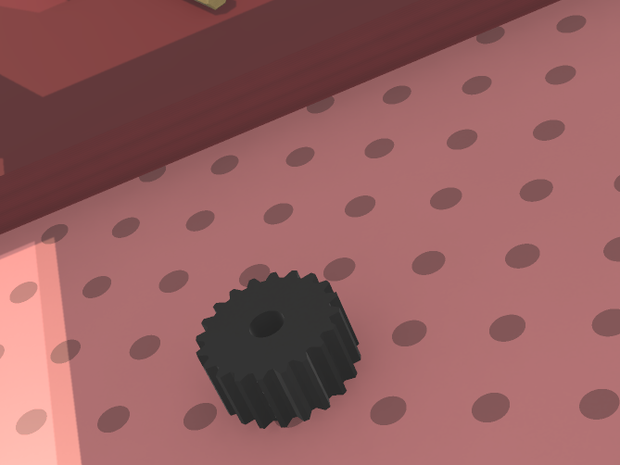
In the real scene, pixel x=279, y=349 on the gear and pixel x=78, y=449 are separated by 5.6 centimetres, point to point.
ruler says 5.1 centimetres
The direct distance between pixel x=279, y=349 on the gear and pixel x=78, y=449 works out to 5.1 centimetres.
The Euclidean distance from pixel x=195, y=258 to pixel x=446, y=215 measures 6 centimetres.
